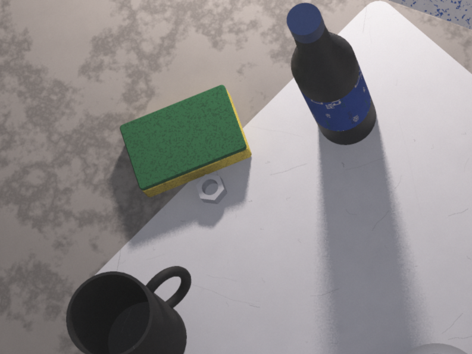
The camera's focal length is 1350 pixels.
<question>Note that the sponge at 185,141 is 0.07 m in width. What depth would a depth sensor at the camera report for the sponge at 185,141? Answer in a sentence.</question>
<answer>In camera coordinates, the sponge at 185,141 has a depth of 1.19 m.</answer>
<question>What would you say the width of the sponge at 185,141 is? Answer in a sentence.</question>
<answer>For the sponge at 185,141, the width is 0.07 m.</answer>
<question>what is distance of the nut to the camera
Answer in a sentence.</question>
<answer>Measured from the camera, the nut is 1.2 m away.</answer>
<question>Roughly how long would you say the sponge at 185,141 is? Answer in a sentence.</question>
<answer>The true length of the sponge at 185,141, not its pixel size, is 0.1 m.</answer>
